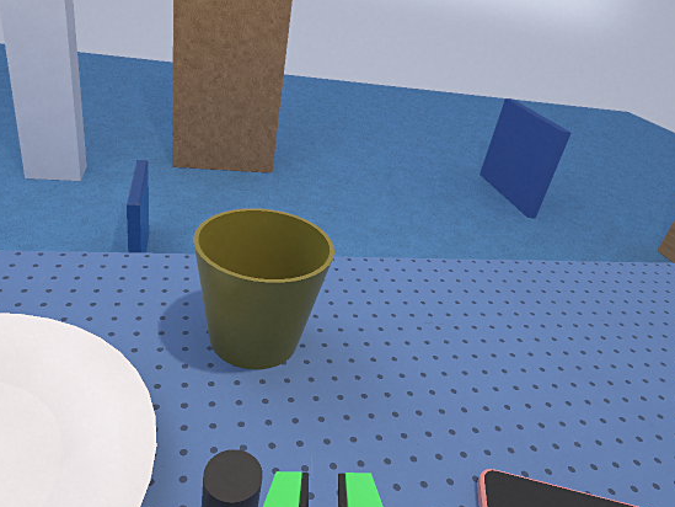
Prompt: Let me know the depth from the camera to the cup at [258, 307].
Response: 30.9 centimetres, roughly.

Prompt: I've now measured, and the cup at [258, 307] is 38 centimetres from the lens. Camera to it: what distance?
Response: That's 38 centimetres.

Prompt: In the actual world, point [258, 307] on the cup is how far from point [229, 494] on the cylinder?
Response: It comes to 14.5 centimetres.

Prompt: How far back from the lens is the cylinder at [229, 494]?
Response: 26.1 centimetres.

